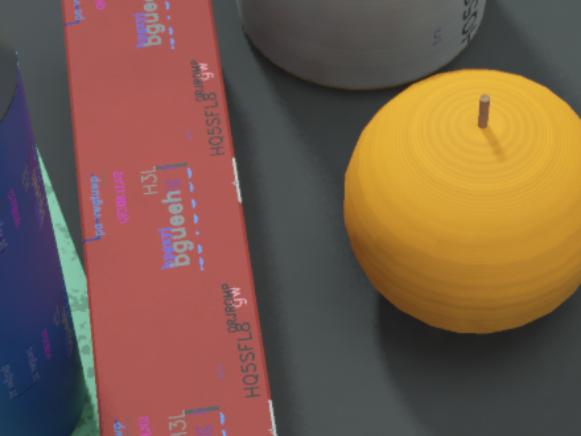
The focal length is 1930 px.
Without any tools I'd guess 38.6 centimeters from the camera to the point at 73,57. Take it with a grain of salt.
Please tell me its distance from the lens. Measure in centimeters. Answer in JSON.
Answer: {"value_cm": 51.1}
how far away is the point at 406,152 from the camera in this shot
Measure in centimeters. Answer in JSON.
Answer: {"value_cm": 47.1}
